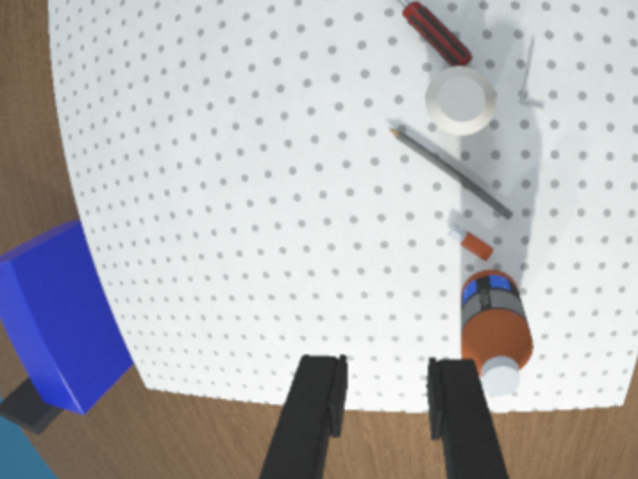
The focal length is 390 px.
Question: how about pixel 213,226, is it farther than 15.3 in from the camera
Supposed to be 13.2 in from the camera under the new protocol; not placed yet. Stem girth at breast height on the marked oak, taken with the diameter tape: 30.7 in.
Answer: yes

